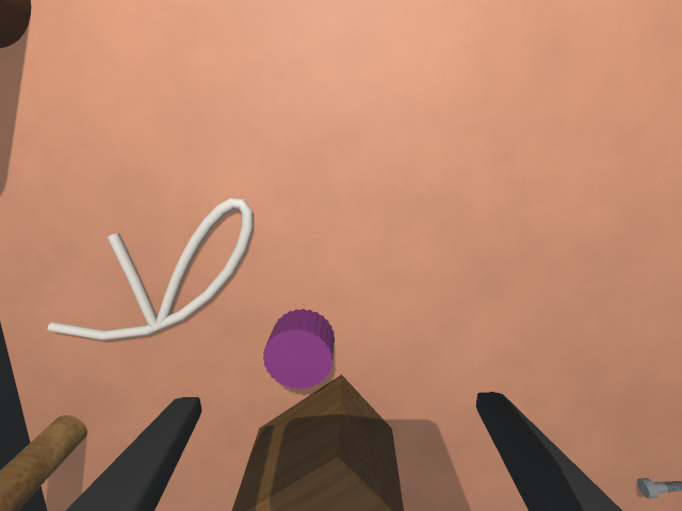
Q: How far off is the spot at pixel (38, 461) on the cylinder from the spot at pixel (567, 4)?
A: ~0.376 metres
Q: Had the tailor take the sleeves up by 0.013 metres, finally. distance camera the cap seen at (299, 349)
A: The depth is 0.184 metres.
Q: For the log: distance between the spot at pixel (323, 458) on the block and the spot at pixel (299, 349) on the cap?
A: Just about 0.053 metres.
